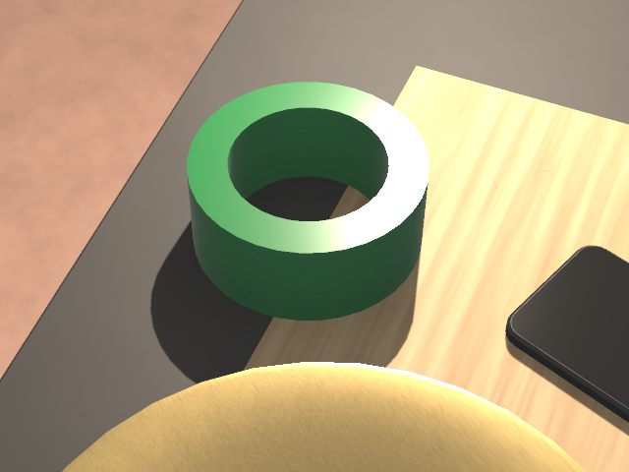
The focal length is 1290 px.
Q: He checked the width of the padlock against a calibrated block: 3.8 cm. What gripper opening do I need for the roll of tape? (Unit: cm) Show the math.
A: Depth ≈ 59.6 cm
Edge pixels: (190, 201), (426, 201)
Size in the image = 426 - 190 = 236 px
Real size = depth * size in the image / focal length = 59.6 * 236 / 1290 = 10.9 cm
